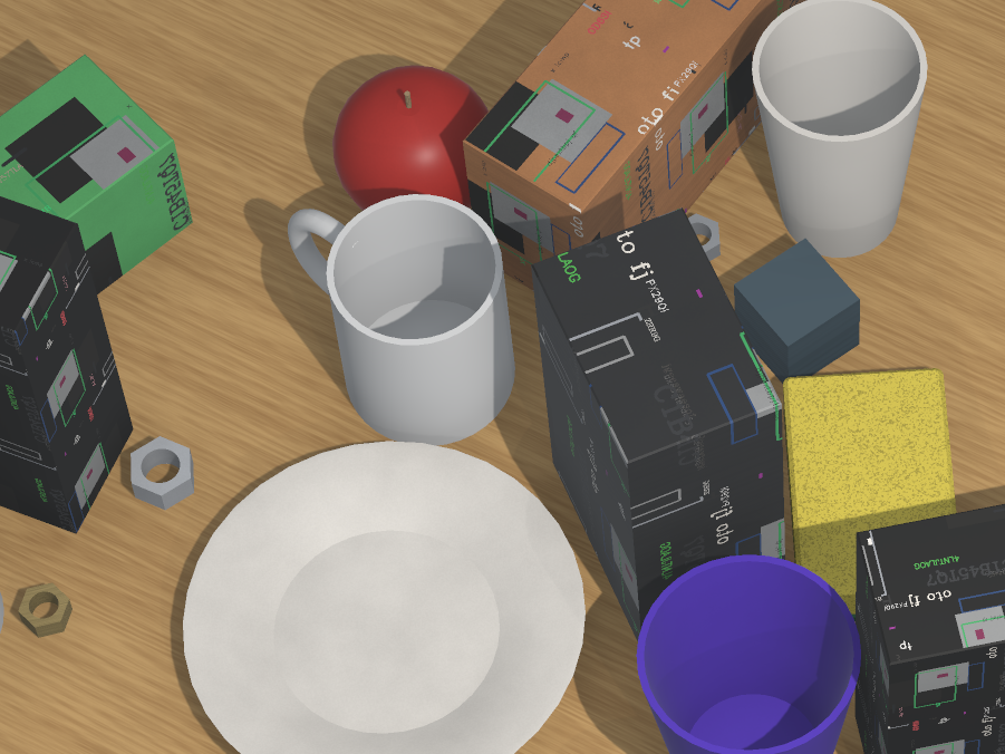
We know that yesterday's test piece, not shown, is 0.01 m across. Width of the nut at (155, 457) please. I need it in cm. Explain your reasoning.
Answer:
Depth ≈ 202.3 cm
Opposite edges: (132, 472), (193, 472)
Apparent span = 193 − 132 = 61 px
Focal length ≈ 4670 px
Actual span = depth × apparent span / focal length = 202.3 × 61 / 4670 = 2.6 cm
